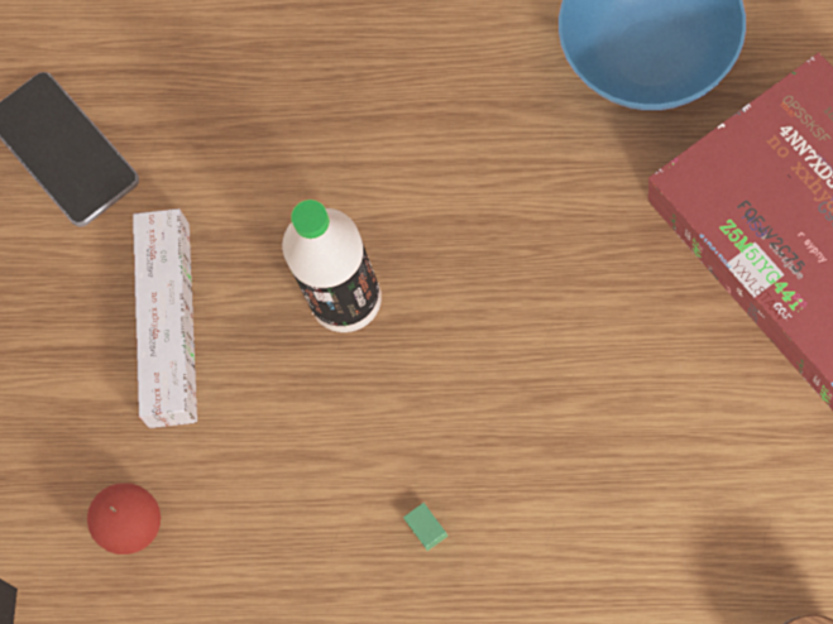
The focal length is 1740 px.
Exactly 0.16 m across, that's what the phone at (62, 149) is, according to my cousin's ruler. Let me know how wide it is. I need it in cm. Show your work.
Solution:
Actual size = 16.0 cm, as given
There's nothing to calculate: the width is 16.0 cm.
